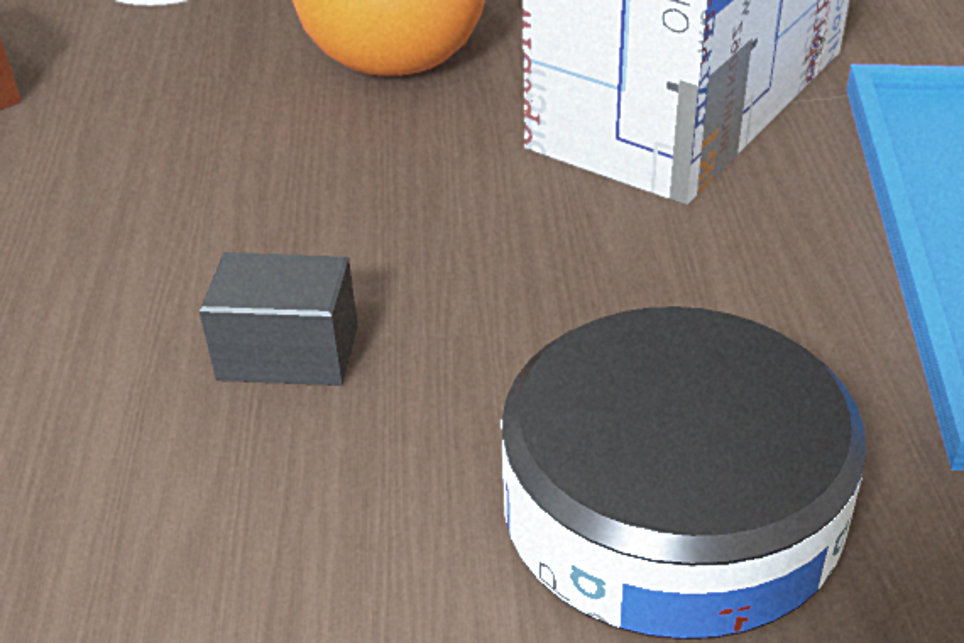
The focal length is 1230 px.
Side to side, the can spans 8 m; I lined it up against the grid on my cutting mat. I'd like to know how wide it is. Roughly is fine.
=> I think there's been a mix-up: it looks like 8cm, not 8 m.
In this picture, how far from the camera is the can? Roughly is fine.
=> 27cm
